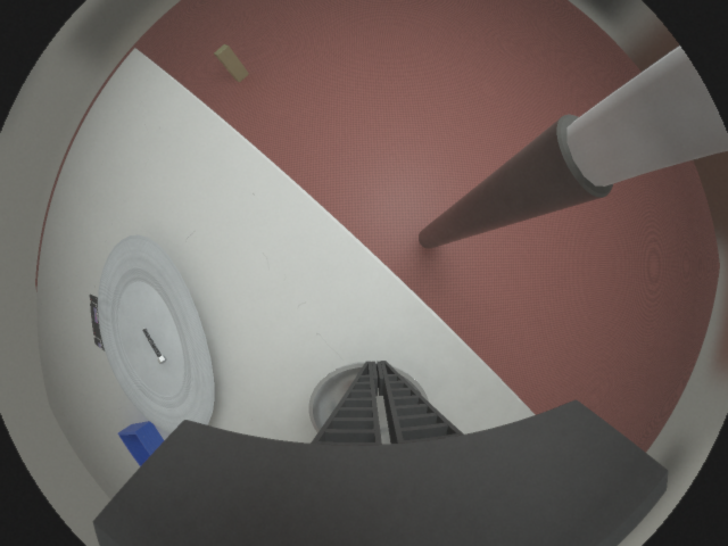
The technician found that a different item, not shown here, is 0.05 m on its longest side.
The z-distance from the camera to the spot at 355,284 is 0.18 m.
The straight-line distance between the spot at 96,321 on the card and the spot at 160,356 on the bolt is 0.21 m.
